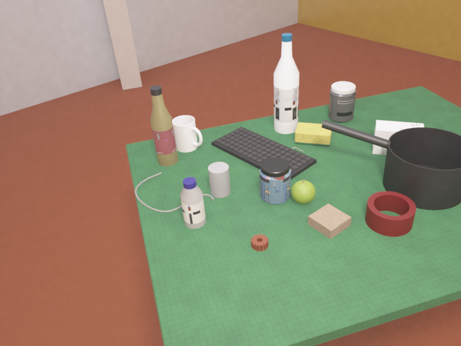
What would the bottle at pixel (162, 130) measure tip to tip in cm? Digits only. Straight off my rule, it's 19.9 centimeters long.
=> 19.9
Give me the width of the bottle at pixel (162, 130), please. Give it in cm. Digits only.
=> 4.9
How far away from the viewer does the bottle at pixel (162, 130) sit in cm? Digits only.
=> 98
